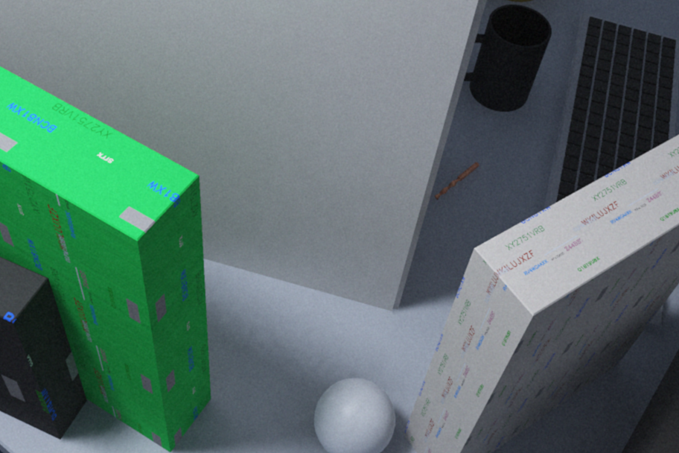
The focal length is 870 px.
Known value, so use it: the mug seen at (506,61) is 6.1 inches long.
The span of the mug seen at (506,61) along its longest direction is 6.1 inches.
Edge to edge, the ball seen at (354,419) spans 3.2 inches.
